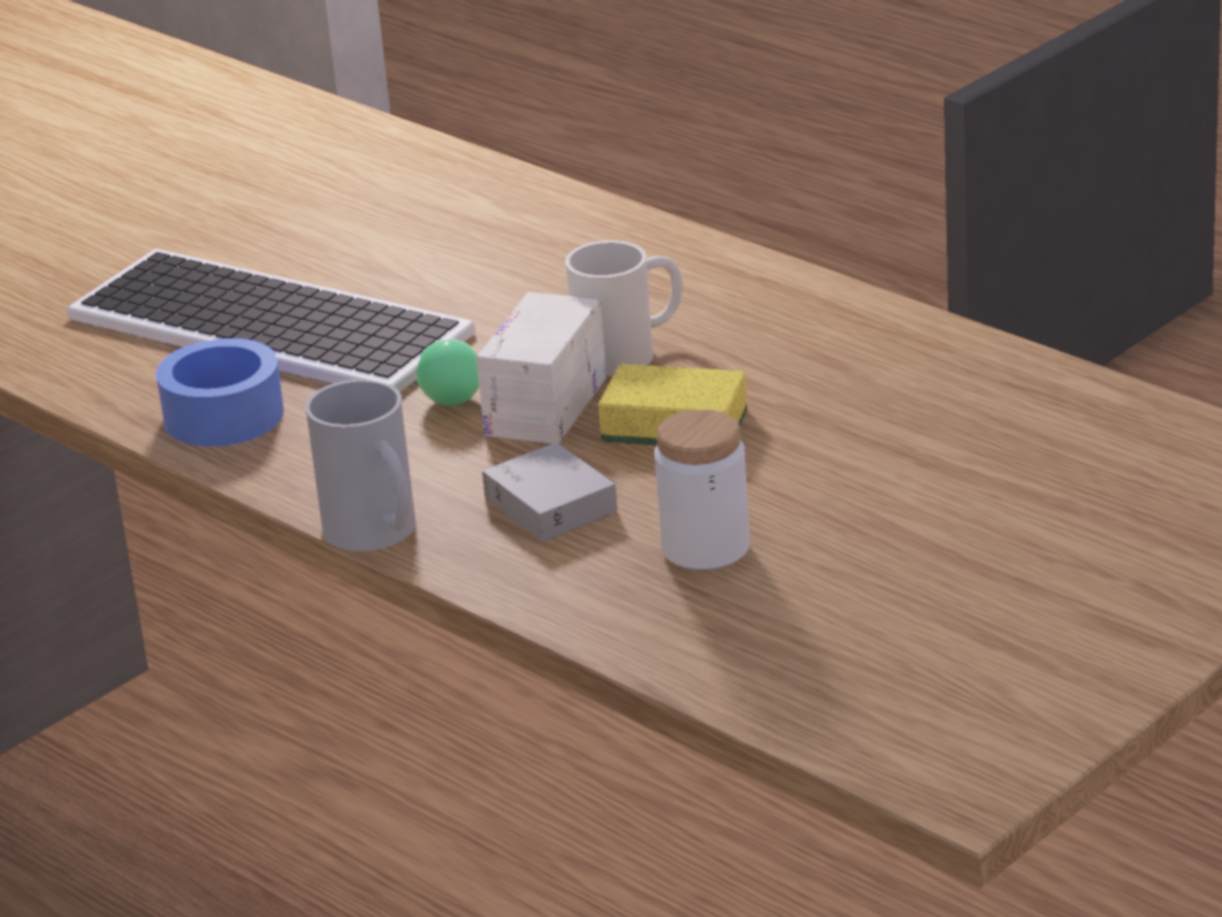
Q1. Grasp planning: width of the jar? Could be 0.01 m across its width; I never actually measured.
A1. Roughly 0.07 m

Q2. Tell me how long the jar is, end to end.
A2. Roughly 0.13 m

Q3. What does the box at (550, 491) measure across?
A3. Roughly 0.08 m

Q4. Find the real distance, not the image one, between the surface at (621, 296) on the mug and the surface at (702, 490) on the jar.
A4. Roughly 0.34 m

